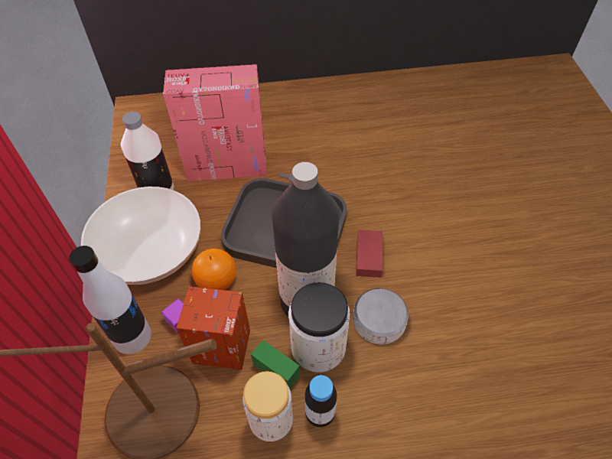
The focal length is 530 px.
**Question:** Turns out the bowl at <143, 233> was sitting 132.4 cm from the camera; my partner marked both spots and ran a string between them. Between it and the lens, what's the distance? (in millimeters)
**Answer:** 1324 mm

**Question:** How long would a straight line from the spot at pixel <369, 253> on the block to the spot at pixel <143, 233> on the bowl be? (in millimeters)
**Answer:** about 560 mm

